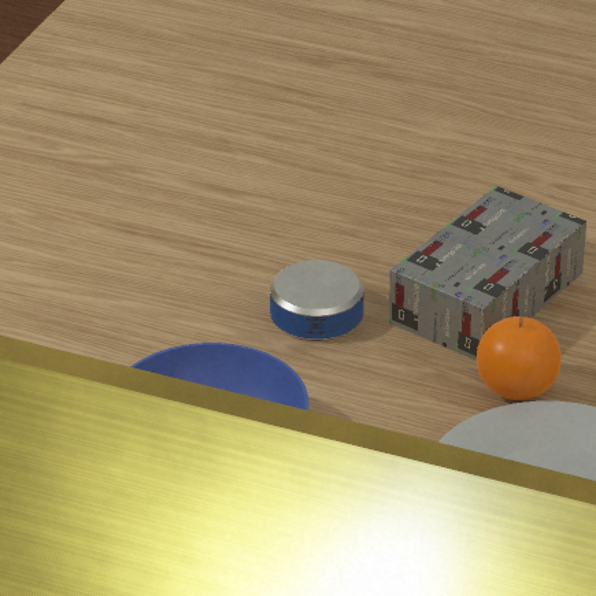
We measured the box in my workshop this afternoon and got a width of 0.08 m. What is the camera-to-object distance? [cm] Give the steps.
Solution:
Physical size ~ 8.0 cm, as given
Edges: (449, 224), (522, 315)
Size in the image = sqrt((522 - 449)**2 + (315 - 224)**2) = 117 px
Focal length ~ 2340 px
Depth = focal length * physical size / size in the image = 2340 * 8.0 / 117 = 160.0 cm
